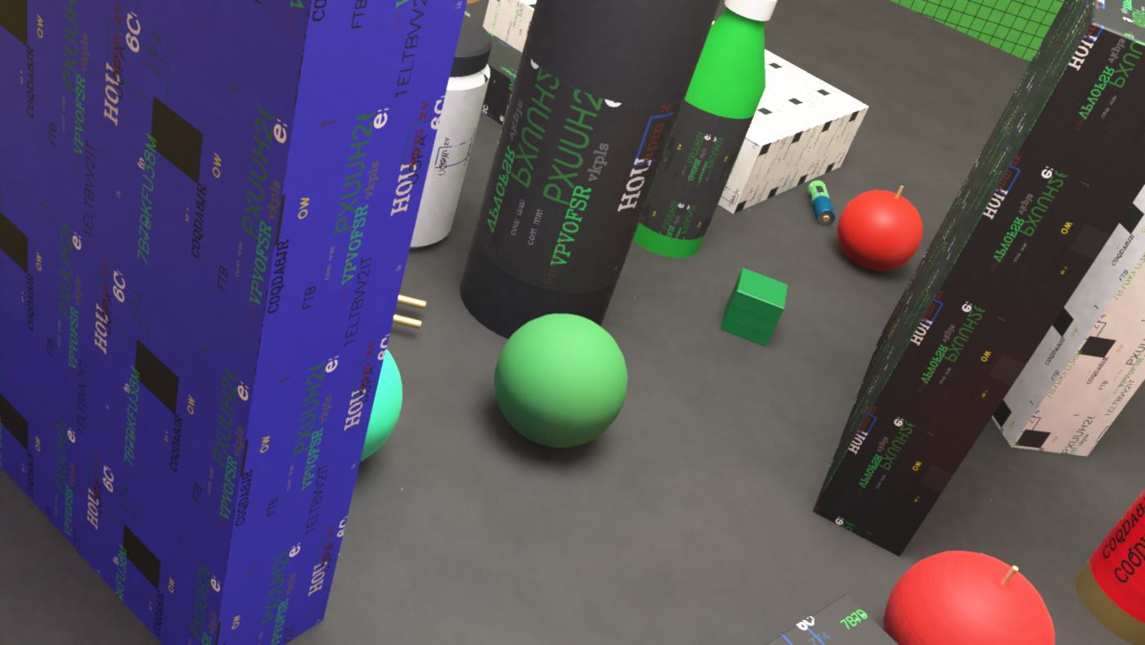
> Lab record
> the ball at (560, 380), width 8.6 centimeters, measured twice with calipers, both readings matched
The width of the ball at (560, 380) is 8.6 centimeters.
